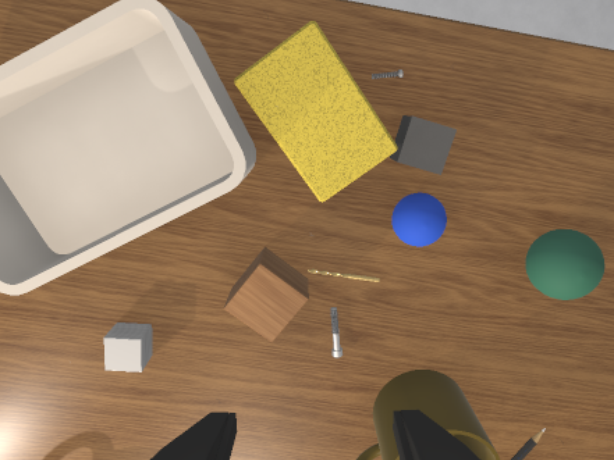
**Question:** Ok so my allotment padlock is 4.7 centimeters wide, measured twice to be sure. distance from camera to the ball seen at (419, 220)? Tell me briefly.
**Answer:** Looks like 35.8 centimeters.

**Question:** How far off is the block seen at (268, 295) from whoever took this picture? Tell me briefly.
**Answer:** 36.6 centimeters, roughly.

